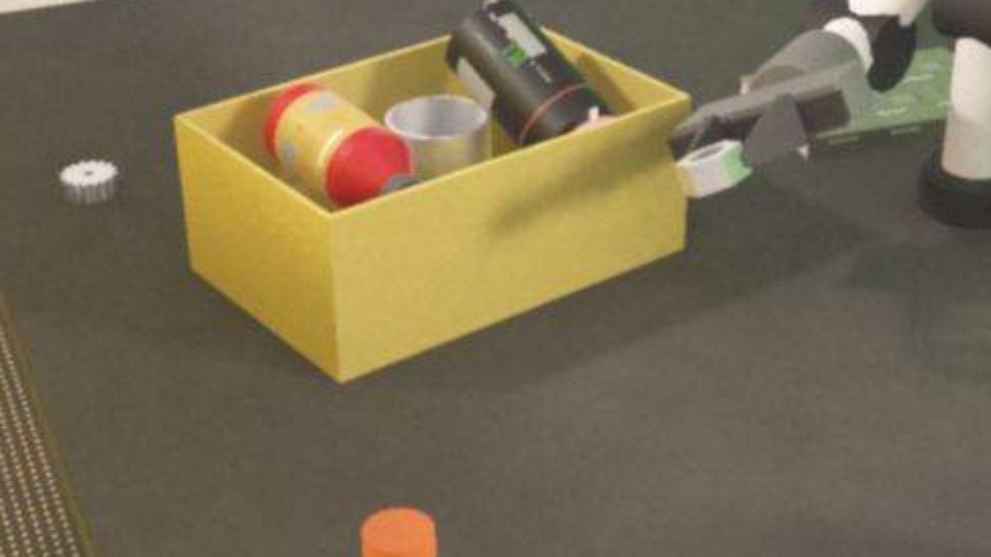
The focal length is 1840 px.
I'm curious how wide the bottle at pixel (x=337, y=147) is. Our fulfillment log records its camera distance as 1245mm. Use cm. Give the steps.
Depth ≈ 124.5 cm (from the question)
Opposite edges: (314, 186), (367, 116)
Size in the image = √((367 - 314)² + (186 - 116)²) = 88 px
Actual size = depth × size in the image / focal length = 124.5 × 88 / 1840 = 6.0 cm
